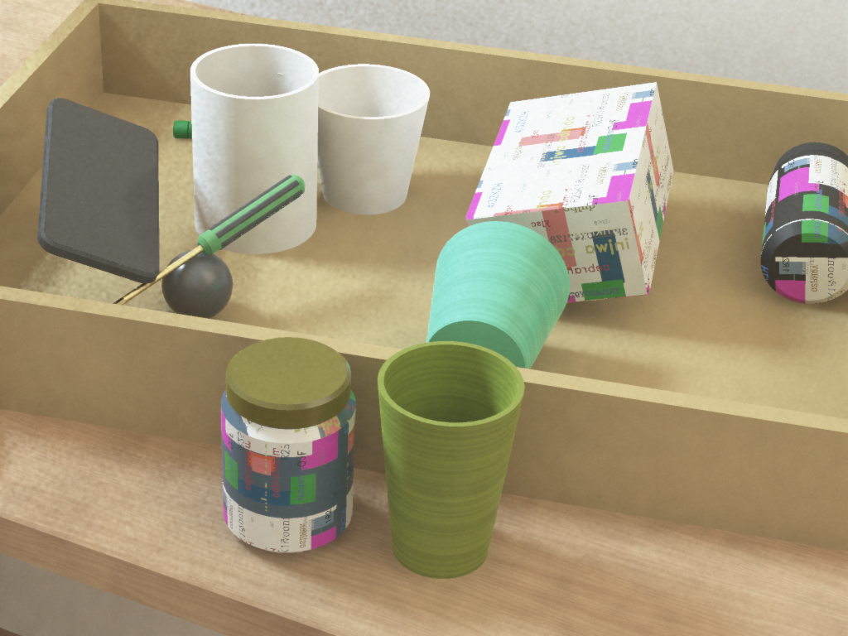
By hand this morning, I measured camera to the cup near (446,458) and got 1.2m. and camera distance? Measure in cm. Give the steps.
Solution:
Distance from the camera = 120.0 cm (as stated)
So the depth is 120.0 cm.
